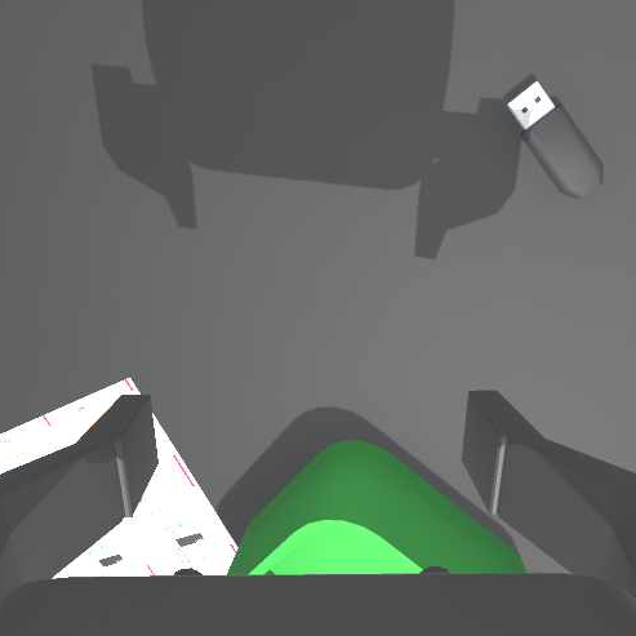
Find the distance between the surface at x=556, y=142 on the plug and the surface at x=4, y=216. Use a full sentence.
Taking depth into account, the surface at x=556, y=142 on the plug and the surface at x=4, y=216 are 10.5 inches apart.
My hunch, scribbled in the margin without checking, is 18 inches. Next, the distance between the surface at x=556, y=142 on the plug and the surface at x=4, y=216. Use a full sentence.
A straight line from the surface at x=556, y=142 on the plug to the surface at x=4, y=216 would be 10.5 inches long.
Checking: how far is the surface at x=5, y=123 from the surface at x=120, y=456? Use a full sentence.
The vector from the surface at x=5, y=123 to the surface at x=120, y=456 has a length of 8.1 inches.
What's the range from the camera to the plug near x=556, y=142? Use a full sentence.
The plug near x=556, y=142 has a depth from the camera of 7.2 inches.
